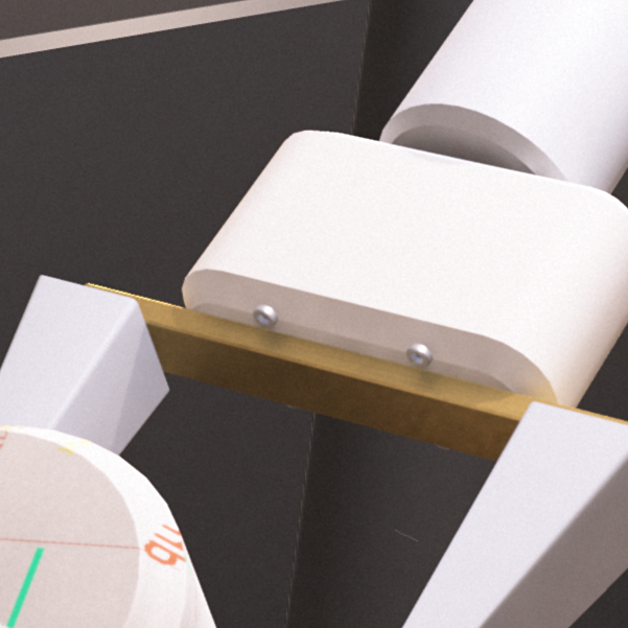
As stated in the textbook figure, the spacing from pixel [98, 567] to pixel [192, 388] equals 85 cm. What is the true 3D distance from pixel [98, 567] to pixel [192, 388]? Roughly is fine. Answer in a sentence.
It comes to 85 cm.
